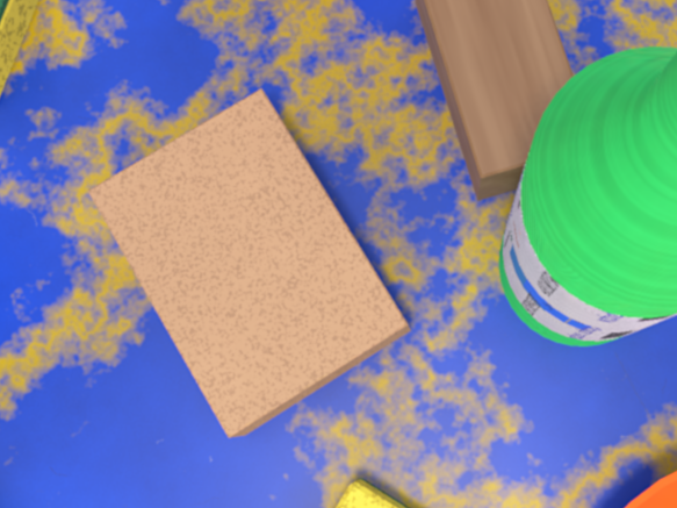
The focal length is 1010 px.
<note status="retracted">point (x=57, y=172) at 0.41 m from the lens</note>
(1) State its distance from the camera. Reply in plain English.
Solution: The distance from the camera to point (x=57, y=172) is 0.494 m.
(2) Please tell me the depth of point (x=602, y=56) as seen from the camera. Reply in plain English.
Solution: Point (x=602, y=56) is at a depth of 0.473 m.
